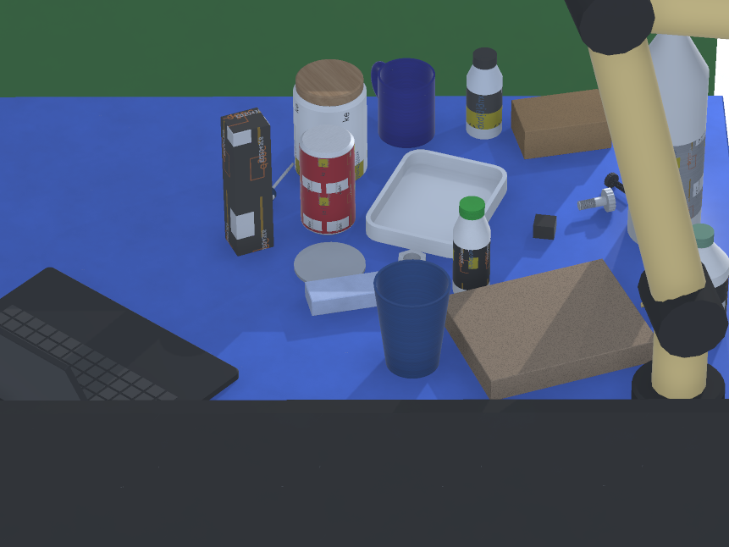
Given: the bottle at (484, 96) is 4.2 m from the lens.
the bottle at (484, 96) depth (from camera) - 4.2 m
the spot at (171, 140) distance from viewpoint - 4.24 m
